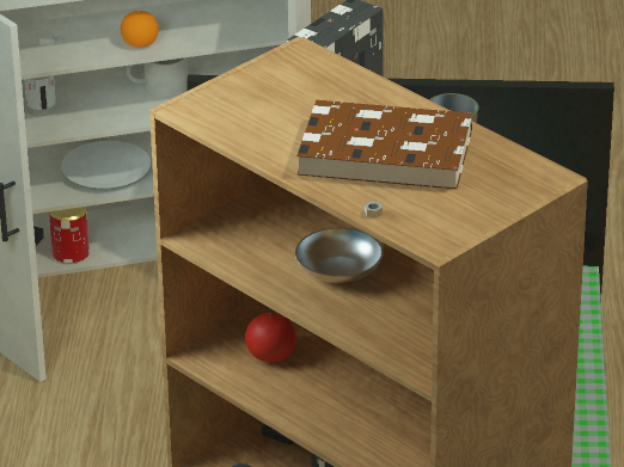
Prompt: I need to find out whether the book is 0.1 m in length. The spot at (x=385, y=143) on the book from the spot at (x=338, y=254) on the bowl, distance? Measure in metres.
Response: 0.24 m

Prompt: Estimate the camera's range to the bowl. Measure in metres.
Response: 3.69 m

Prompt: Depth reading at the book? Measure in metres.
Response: 3.5 m

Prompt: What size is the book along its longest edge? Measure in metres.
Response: 0.2 m

